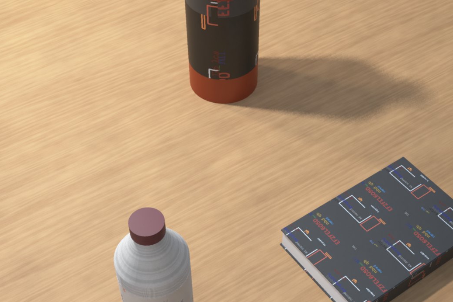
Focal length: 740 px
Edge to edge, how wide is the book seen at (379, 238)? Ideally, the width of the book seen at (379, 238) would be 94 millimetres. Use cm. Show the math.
Depth ≈ 78.0 cm
Opposite edges: (349, 188), (415, 283)
Size in pixels = √((415 - 349)² + (283 - 188)²) = 116 px
Real size = depth × size in pixels / focal length = 78.0 × 116 / 740 = 12.2 cm
